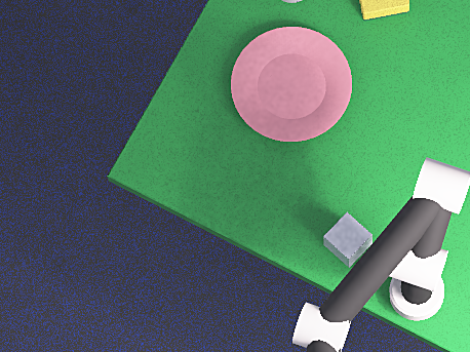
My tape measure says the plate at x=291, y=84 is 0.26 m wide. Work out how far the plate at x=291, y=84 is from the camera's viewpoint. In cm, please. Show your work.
Actual size = 26.0 cm (from the question)
Endpoints: (231, 84), (351, 84)
Apparent size = 351 - 231 = 120 px
Focal length: about 2460 px
Depth = focal length * actual size / apparent size = 2460 * 26.0 / 120 = 533.0 cm
